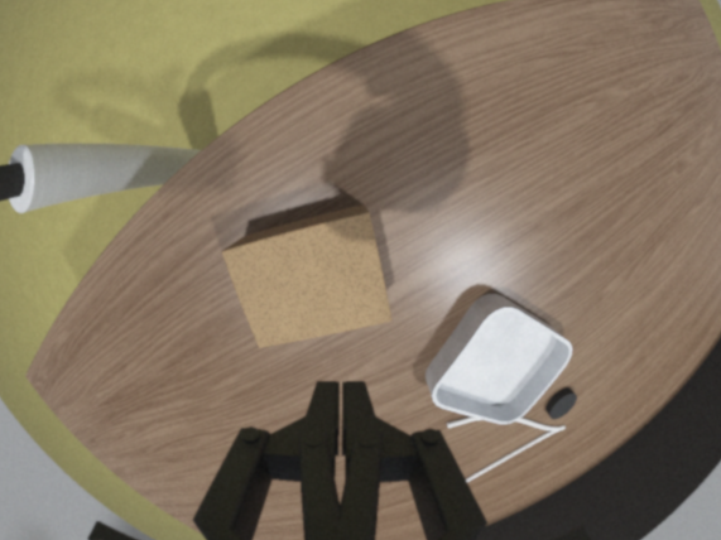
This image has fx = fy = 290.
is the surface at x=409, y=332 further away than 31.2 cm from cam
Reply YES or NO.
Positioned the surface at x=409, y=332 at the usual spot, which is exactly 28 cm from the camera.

NO

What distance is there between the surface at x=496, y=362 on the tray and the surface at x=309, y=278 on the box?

Around 23.5 cm

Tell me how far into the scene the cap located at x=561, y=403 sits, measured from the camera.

Around 31.8 cm

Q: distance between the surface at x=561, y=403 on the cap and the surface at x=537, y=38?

Around 44.8 cm

